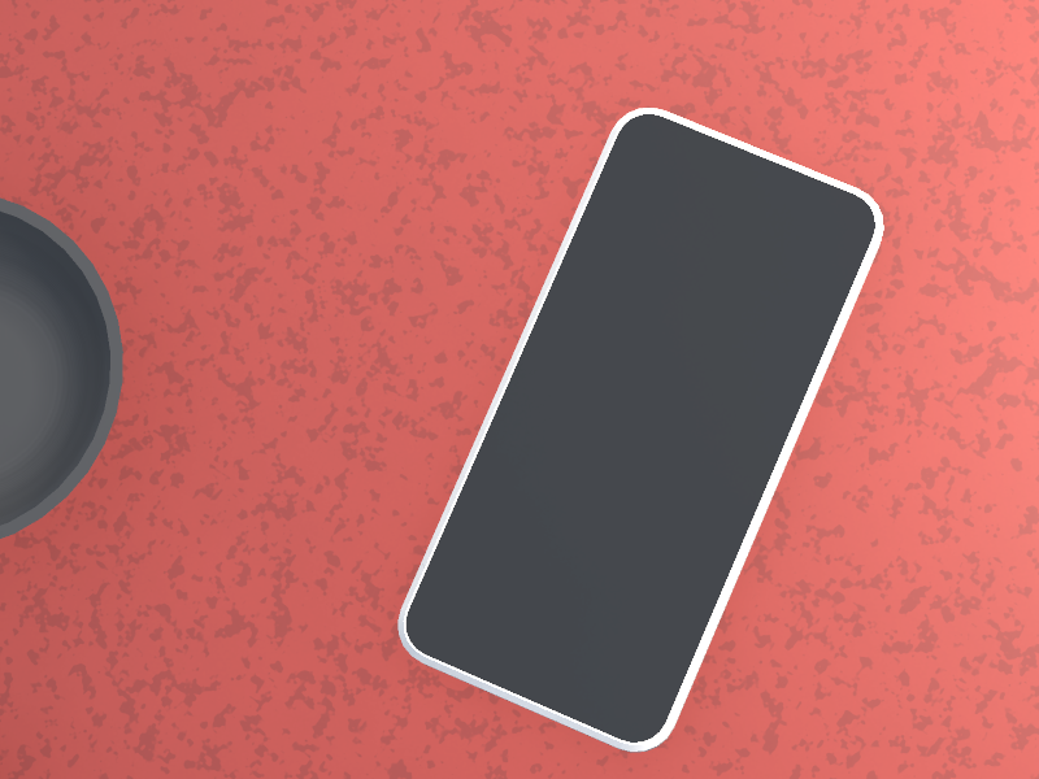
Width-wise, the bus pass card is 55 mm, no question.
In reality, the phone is 69 mm wide.
